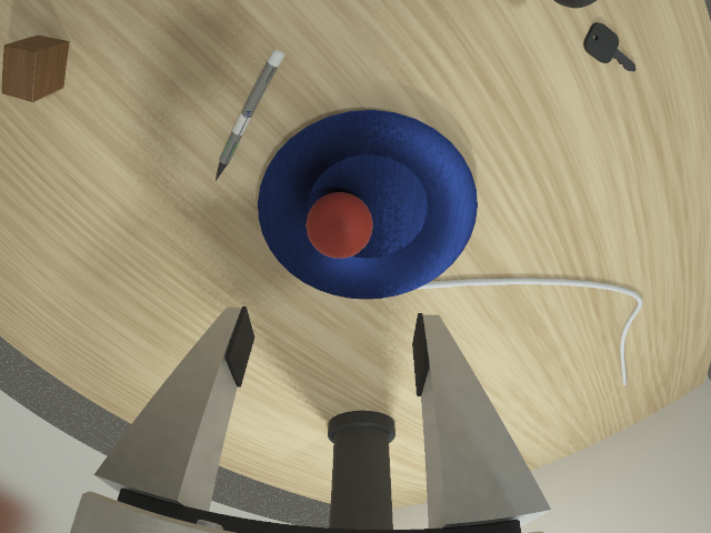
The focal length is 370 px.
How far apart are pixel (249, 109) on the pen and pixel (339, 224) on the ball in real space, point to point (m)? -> 0.089
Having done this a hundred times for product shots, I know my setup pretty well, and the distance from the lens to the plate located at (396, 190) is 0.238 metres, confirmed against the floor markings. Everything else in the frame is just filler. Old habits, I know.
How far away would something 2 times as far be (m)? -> 0.476
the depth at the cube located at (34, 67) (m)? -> 0.139
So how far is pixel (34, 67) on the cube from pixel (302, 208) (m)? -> 0.21
